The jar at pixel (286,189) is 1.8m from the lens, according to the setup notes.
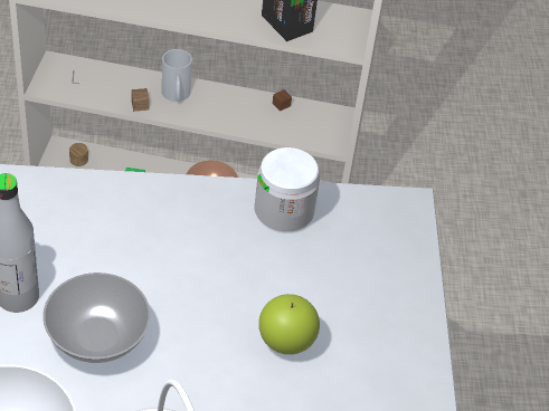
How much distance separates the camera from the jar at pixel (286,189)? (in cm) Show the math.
Depth = 180.0 cm (from the question)
So the depth is 180.0 cm.
